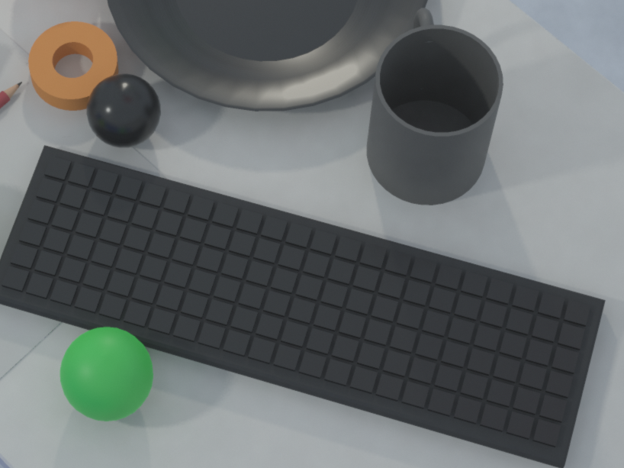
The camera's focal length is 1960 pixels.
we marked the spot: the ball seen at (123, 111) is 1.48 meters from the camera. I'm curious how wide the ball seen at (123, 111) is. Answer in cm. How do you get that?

Depth = 148.0 cm (given)
Edges: (90, 127), (156, 94)
Span in pixels = sqrt((156 - 90)^2 + (127 - 94)^2) = 74 px
Real span = depth * span in pixels / focal length = 148.0 * 74 / 1960 = 5.6 cm
